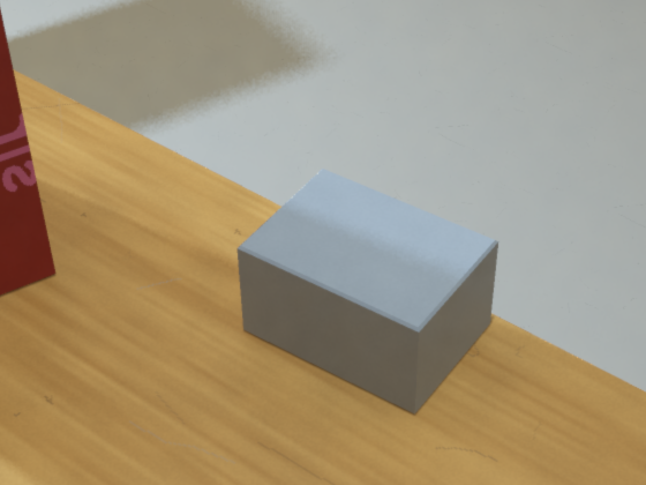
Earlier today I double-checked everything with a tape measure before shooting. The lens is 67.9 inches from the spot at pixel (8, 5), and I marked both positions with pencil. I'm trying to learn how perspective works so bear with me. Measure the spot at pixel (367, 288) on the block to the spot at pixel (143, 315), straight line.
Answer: ~2.3 inches
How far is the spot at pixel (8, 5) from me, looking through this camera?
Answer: 67.9 inches
